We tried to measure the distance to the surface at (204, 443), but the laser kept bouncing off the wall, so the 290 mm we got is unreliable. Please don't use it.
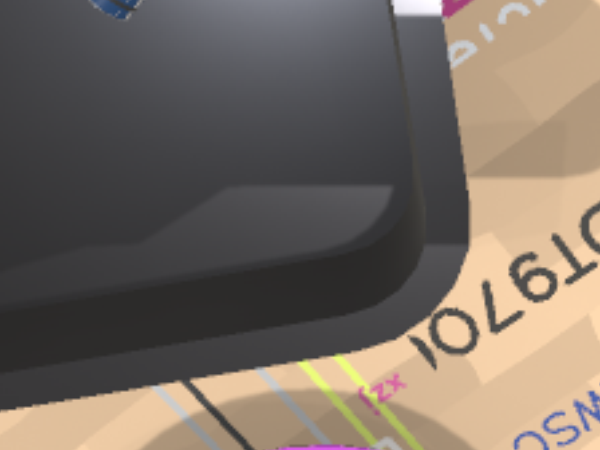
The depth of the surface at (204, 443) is 209 mm.
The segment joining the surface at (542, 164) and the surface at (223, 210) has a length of 60 mm.
